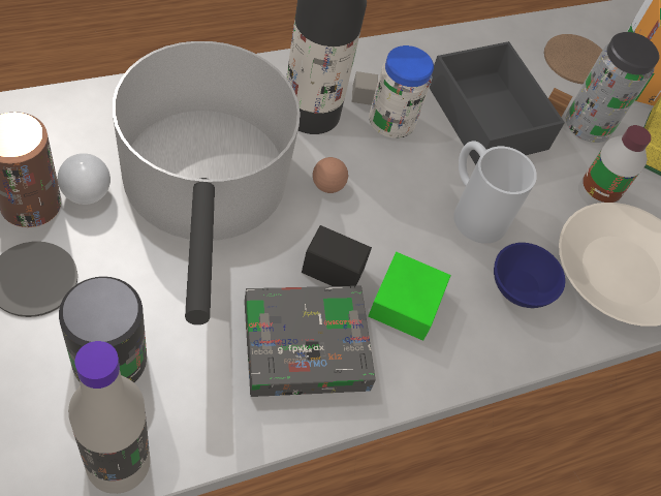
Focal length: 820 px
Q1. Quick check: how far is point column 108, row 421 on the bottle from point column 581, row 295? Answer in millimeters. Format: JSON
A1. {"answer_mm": 554}

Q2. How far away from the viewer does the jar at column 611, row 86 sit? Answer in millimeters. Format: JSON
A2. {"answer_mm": 1015}

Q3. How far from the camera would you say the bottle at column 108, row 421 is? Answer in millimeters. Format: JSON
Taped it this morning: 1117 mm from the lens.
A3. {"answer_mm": 1117}

